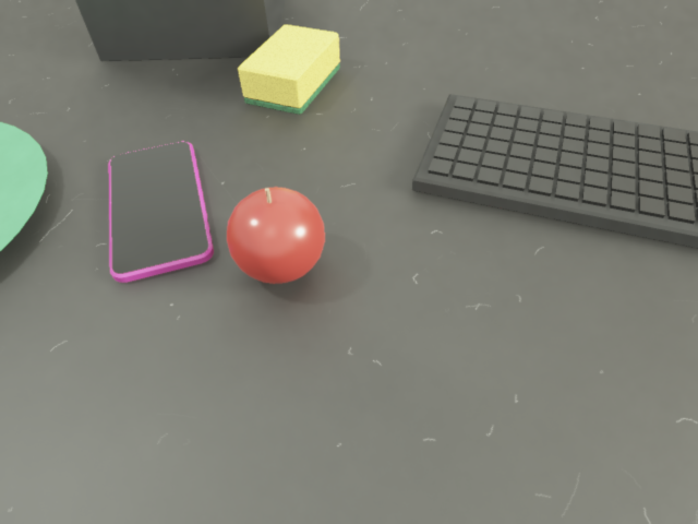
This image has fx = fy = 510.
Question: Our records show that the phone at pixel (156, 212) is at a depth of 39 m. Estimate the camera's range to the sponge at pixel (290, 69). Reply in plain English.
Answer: It's roughly 46.9 centimetres from the lens.

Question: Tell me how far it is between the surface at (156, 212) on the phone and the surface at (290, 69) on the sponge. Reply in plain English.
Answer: roughly 18.4 centimetres

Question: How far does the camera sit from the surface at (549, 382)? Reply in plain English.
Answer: Depth: 29.4 centimetres.

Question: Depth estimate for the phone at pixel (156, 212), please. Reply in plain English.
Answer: Roughly 39 centimetres. The 39 m figure must have the wrong number or unit.

